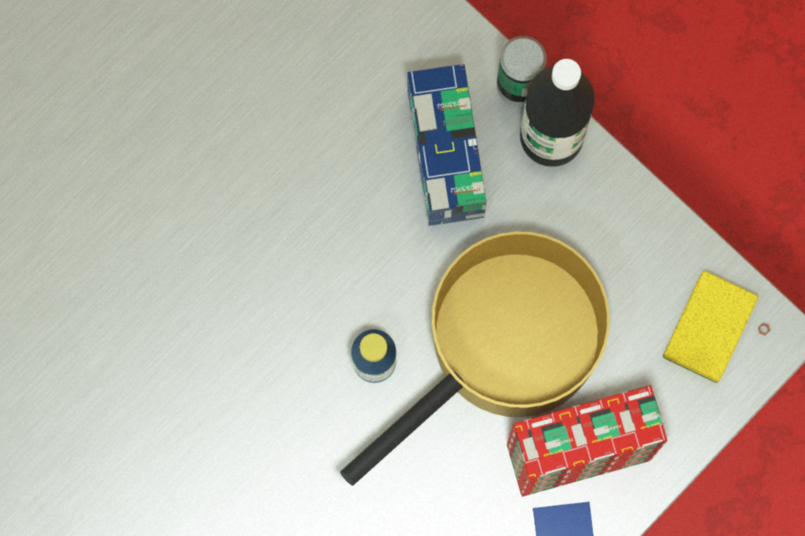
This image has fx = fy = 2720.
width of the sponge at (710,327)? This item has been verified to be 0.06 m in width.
0.06 m

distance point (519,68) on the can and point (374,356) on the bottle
0.31 m

